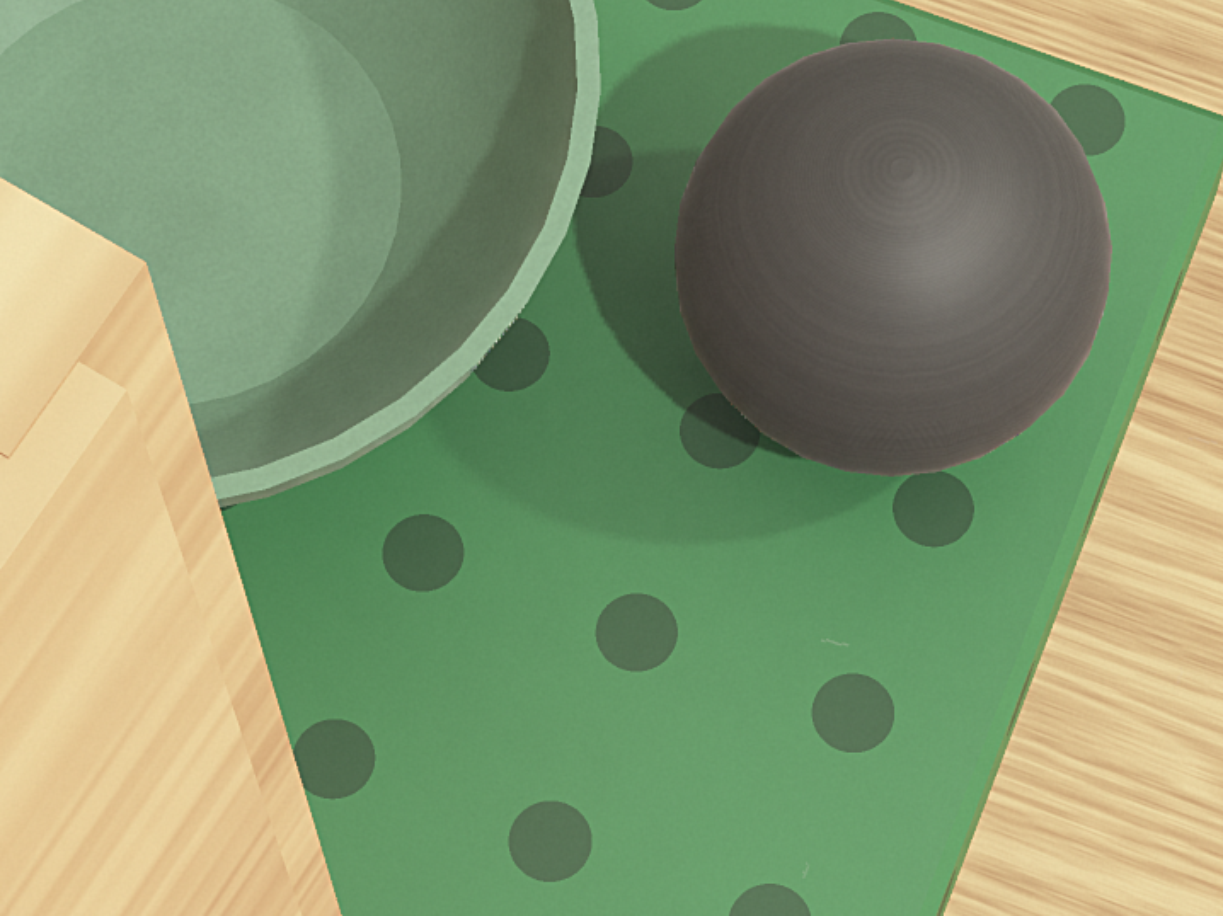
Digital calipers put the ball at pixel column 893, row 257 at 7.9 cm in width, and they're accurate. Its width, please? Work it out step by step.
True size: about 7.9 cm (from the question)
No estimate is needed, so the answer is 7.9 cm.
